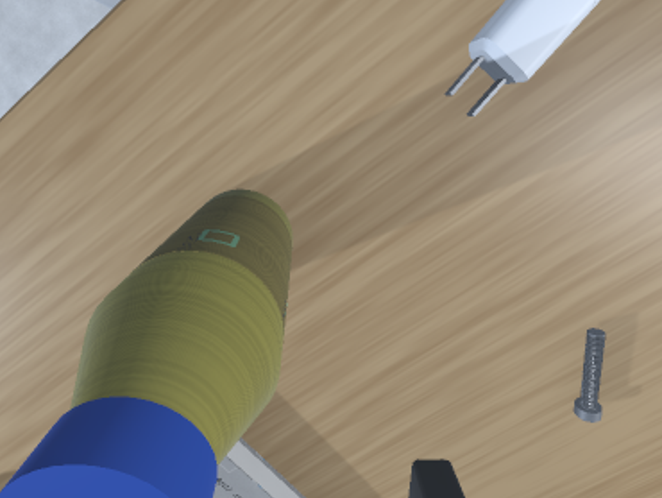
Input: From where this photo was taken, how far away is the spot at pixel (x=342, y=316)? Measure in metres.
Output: roughly 0.206 m
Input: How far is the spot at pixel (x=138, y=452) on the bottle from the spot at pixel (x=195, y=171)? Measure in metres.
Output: roughly 0.142 m
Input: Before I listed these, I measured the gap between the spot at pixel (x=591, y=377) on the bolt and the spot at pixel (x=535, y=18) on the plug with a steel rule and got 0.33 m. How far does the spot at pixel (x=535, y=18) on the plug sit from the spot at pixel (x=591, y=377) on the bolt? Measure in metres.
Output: 0.33 m
